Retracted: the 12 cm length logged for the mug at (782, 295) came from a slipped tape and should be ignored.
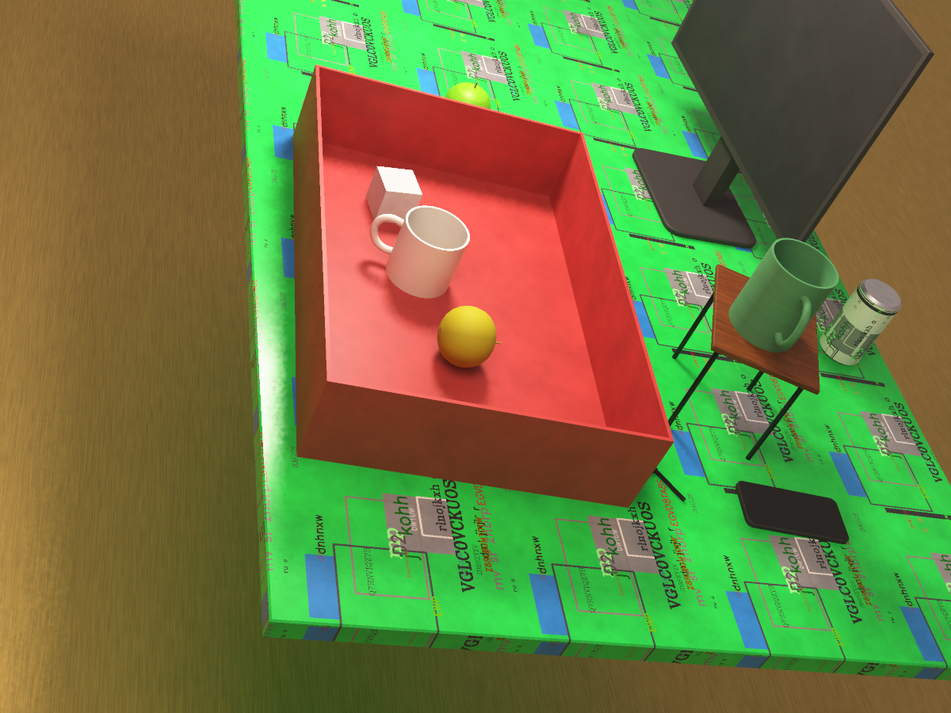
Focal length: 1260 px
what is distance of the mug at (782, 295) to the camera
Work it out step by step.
Real span ≈ 14.1 cm
Edges: (751, 343), (815, 248)
Span in the image = sqrt((815 - 751)^2 + (343 - 248)^2) = 115 px
Distance = focal length * real span / span in the image = 1260 * 14.1 / 115 = 154.5 cm
